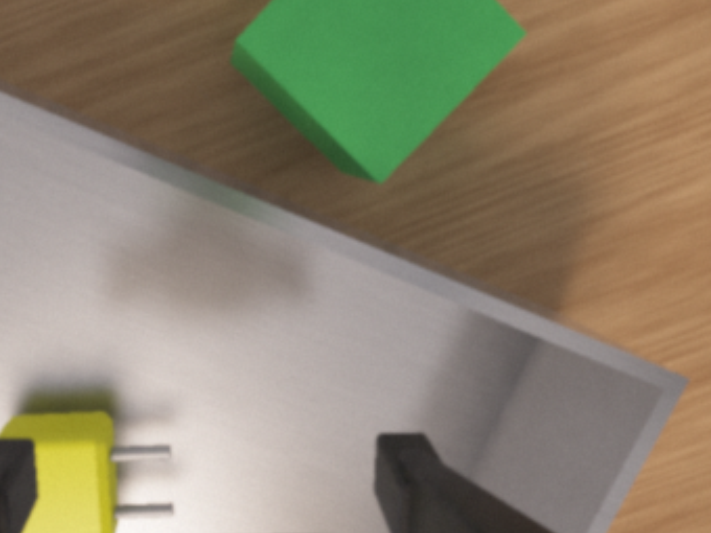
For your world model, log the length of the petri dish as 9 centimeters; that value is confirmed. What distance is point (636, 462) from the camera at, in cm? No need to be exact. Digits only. 18
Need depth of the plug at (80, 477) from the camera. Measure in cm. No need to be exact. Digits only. 18
